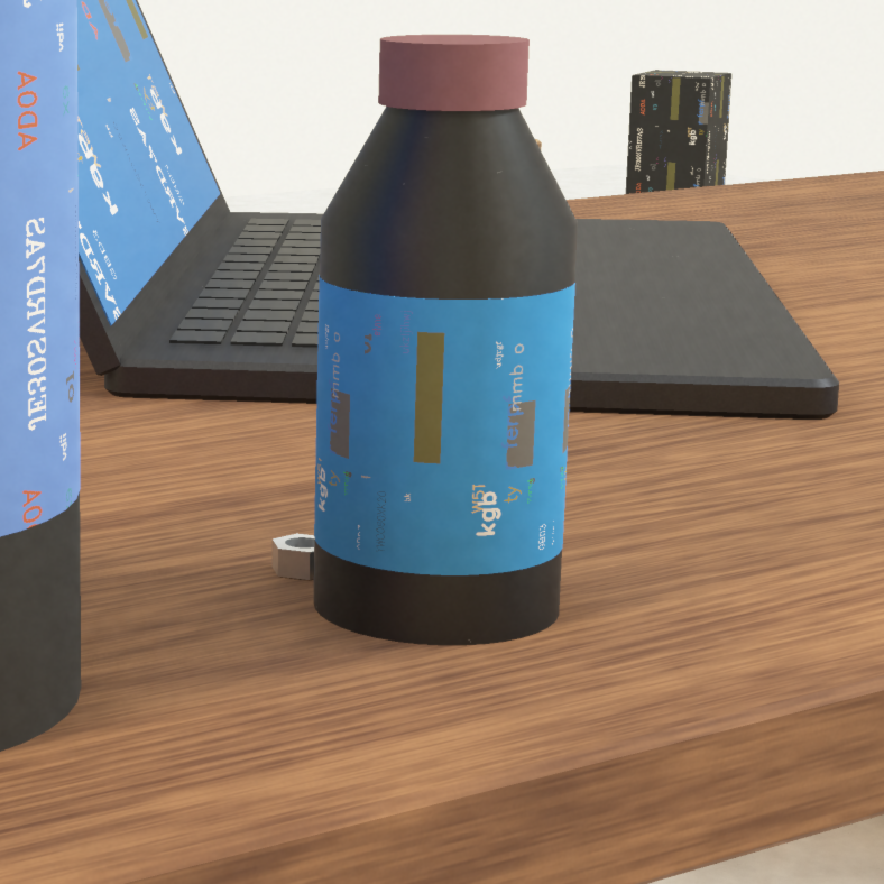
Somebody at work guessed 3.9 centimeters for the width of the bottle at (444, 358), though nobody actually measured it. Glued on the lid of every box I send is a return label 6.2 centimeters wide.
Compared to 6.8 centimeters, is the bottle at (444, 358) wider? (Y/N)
N
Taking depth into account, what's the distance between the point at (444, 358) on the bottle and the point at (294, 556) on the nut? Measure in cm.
The Euclidean distance from the point at (444, 358) on the bottle to the point at (294, 556) on the nut measures 7.5 centimeters.
